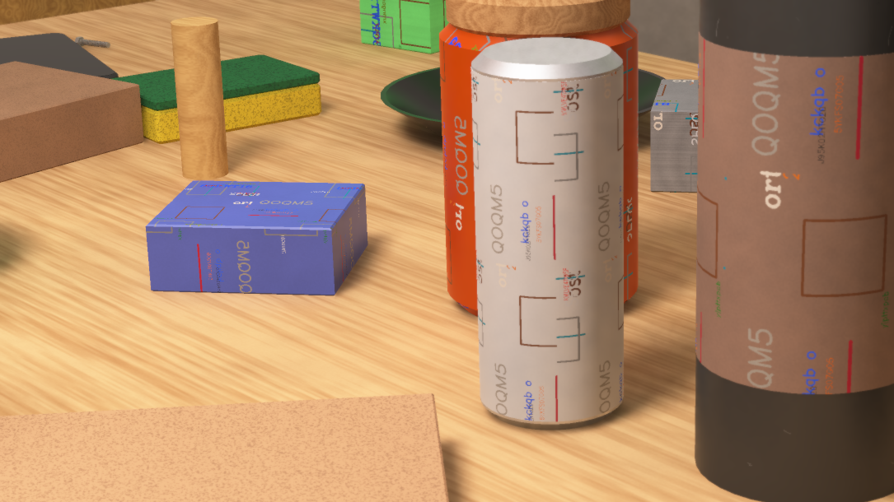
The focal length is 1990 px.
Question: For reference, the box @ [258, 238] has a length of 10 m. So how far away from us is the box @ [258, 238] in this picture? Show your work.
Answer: 10 m can't be right, so I'll go by the picture.
Actual size: about 10.3 cm
Endpoints: (146, 236), (366, 240)
Size in the image = sqrt((366 - 146)^2 + (240 - 236)^2) = 220 px
Depth = focal length * actual size / size in the image = 1990 * 10.3 / 220 = 93.2 cm
